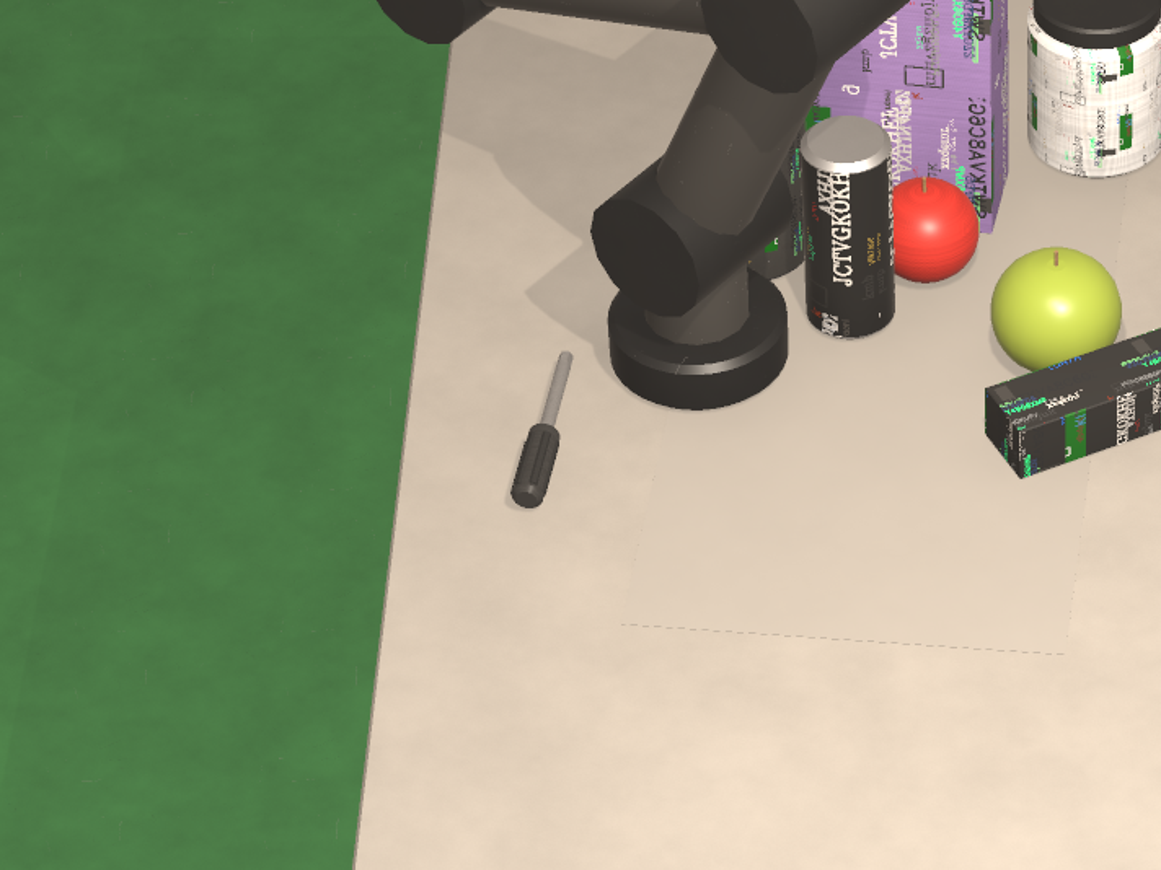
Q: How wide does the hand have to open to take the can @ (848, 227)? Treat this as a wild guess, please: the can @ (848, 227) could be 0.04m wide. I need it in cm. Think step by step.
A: Distance ~ 306.9 cm
Edges: (804, 228), (892, 225)
Apparent span = sqrt((892 - 804)**2 + (228 - 225)**2) = 88 px
Focal length ~ 5250 px
Physical span = distance * apparent span / focal length = 306.9 * 88 / 5250 = 5.1 cm
